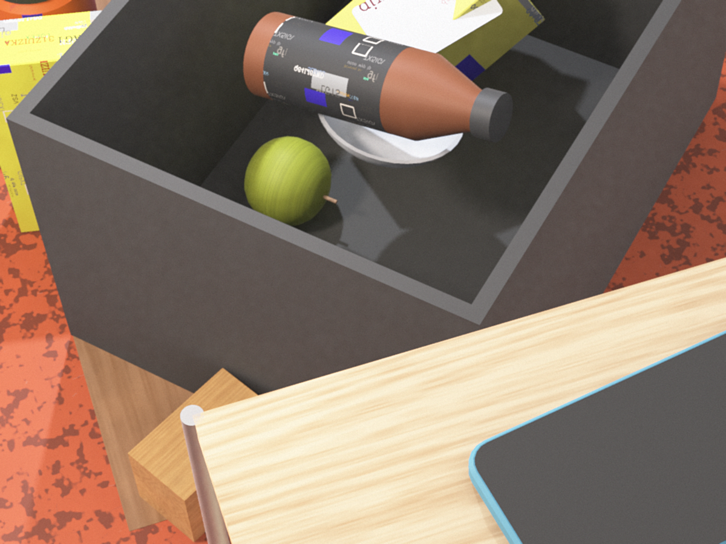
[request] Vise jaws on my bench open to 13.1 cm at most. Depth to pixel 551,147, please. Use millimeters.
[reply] about 1208 mm
